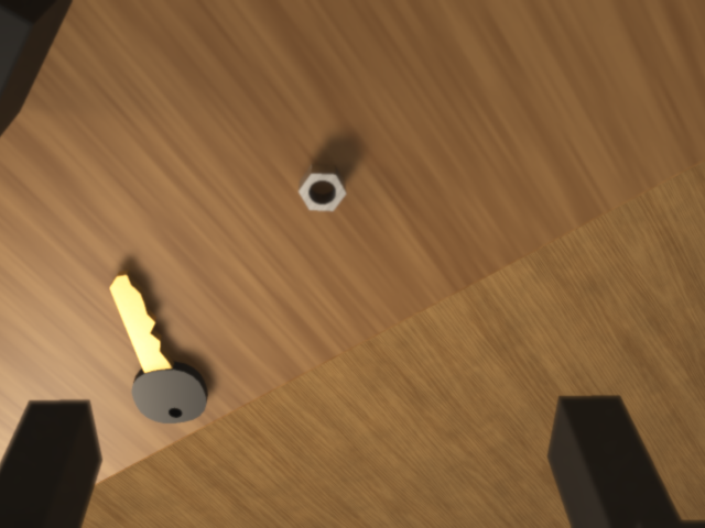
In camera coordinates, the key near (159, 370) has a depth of 0.215 meters.
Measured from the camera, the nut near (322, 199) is 0.187 meters away.
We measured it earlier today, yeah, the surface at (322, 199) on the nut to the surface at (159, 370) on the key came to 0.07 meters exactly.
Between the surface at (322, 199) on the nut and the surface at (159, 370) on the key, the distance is 0.07 meters.
